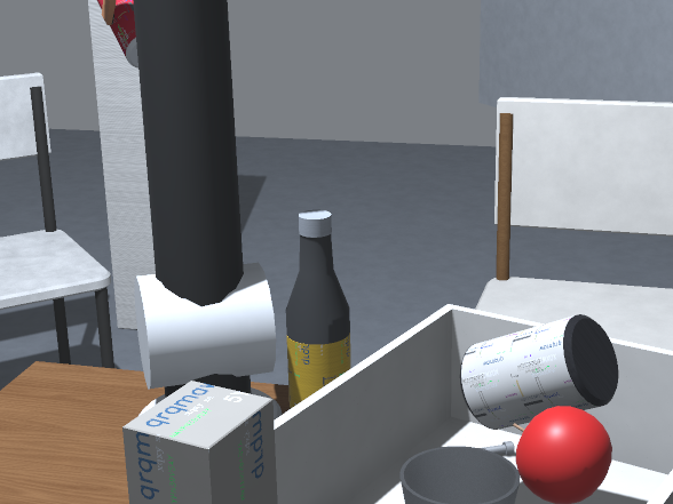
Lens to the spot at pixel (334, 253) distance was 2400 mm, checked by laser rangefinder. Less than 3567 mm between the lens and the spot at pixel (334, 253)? Yes
